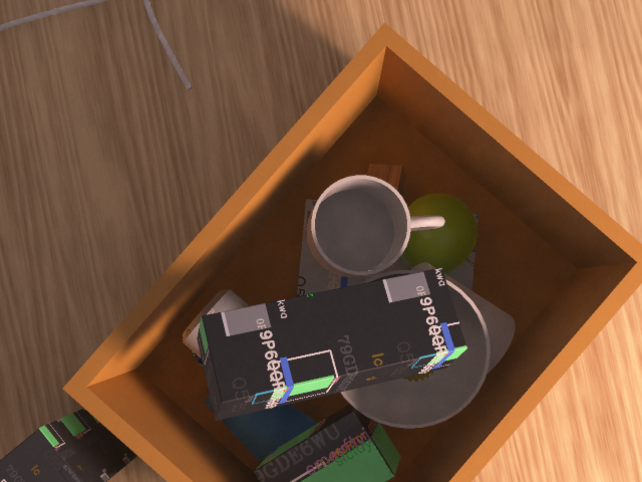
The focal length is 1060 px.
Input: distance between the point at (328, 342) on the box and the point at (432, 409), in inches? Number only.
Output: 6
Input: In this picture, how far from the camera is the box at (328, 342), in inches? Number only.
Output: 32.9
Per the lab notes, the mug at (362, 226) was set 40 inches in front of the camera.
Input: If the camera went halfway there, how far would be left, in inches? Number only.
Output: 20
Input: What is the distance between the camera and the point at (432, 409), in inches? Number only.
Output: 37.4
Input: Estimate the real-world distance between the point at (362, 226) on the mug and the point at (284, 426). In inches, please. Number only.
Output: 8.2
